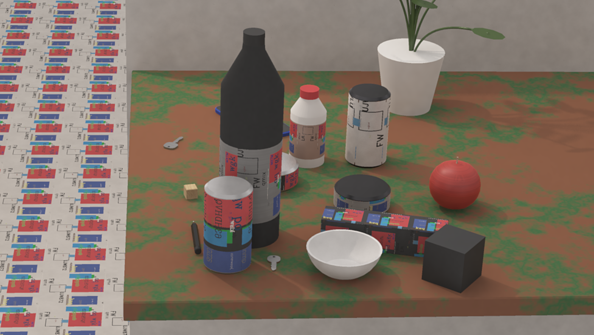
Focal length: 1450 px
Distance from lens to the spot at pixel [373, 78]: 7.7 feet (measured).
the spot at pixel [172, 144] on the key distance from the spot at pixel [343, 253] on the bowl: 1.3 feet
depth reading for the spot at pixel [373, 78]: 7.7 feet
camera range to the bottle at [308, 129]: 6.6 feet
